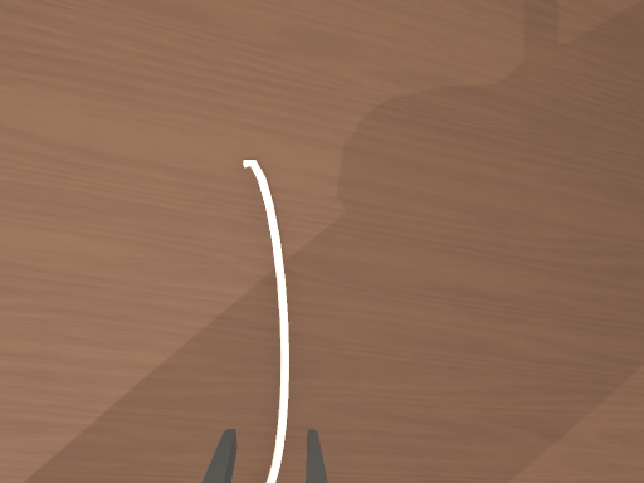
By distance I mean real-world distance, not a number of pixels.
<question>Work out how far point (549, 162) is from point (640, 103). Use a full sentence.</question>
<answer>Measured point to point, point (549, 162) and point (640, 103) are 10.5 centimetres apart.</answer>
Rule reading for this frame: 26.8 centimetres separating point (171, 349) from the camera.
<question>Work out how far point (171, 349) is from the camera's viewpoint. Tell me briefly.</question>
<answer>The depth of point (171, 349) is 26.8 centimetres.</answer>
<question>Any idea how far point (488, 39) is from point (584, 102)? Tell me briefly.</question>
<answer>Straight-line distance, point (488, 39) to point (584, 102): 8.8 centimetres.</answer>
